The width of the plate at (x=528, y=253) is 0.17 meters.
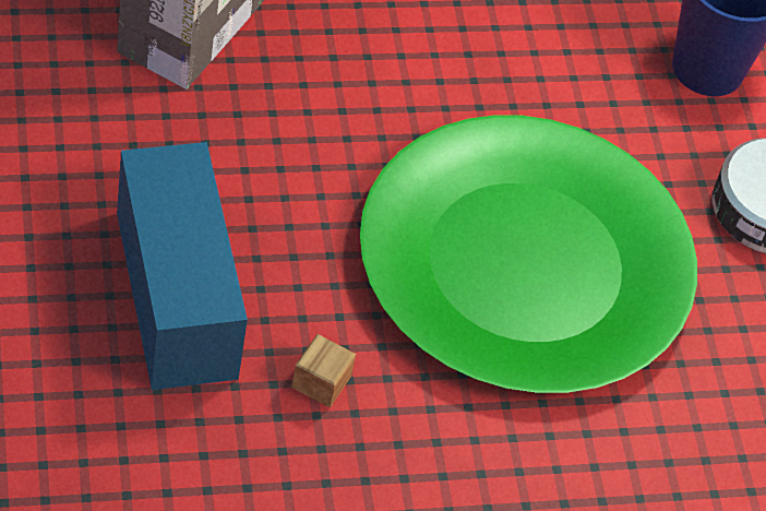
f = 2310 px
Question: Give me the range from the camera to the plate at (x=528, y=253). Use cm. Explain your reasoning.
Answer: Actual size ≈ 17.0 cm, as given
Endpoints: (365, 207), (693, 300)
Apparent size = √((693 - 365)² + (300 - 207)²) = 341 px
Distance from the camera = focal length × actual size / apparent size = 2310 × 17.0 / 341 = 115.2 cm
